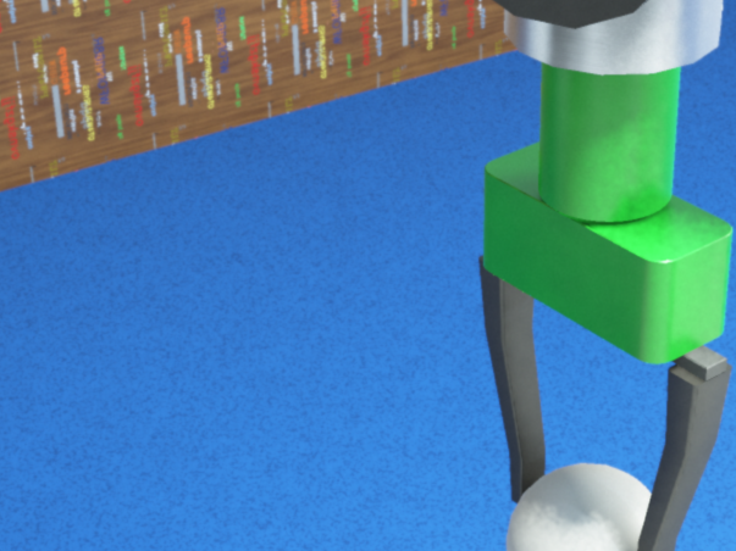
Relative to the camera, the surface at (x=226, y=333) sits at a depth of 2.987 m.
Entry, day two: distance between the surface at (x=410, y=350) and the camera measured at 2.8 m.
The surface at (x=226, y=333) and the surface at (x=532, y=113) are 0.904 m apart.
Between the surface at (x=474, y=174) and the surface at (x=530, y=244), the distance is 2.624 m.
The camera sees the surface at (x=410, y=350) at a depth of 2.8 m.
